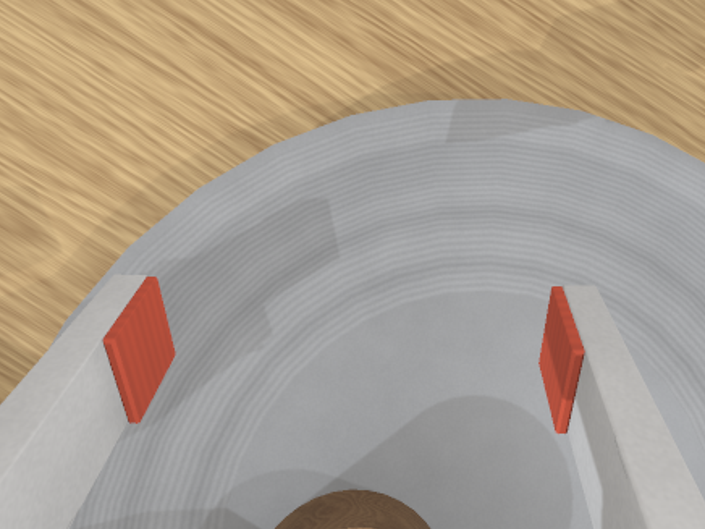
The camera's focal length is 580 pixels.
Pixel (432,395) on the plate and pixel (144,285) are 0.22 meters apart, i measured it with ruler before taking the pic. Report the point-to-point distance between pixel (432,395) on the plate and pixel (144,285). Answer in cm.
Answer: According to the information above, 22cm.
